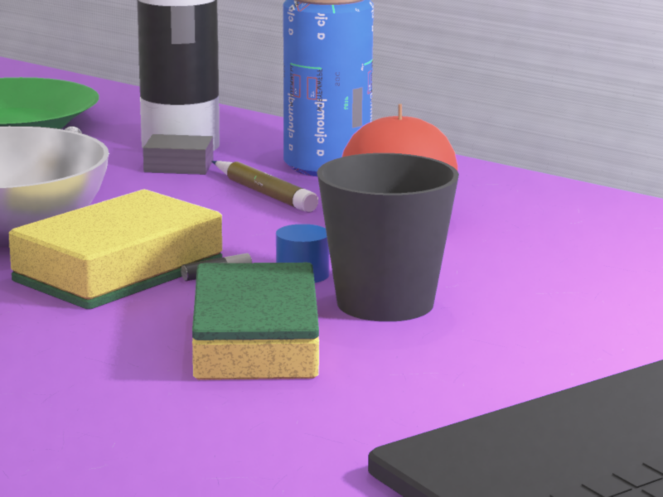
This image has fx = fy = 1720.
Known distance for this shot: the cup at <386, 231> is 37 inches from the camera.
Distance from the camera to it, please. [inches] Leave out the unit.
37
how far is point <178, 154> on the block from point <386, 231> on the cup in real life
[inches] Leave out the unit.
12.5
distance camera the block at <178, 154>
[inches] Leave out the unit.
48
